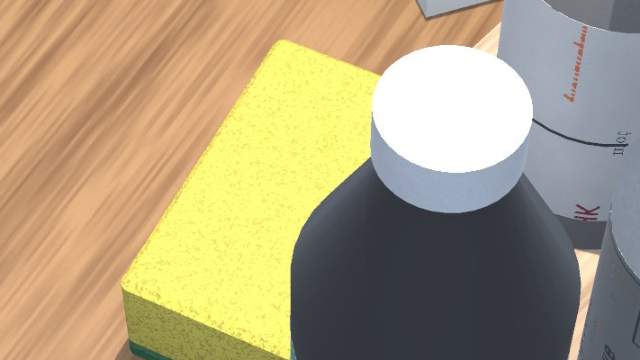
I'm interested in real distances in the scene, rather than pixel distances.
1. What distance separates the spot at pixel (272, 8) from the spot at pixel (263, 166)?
99 mm
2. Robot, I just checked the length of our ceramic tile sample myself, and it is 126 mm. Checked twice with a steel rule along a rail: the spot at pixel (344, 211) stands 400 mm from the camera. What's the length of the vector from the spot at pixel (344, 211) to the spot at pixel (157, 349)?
165 mm
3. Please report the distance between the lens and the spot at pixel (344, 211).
400 mm
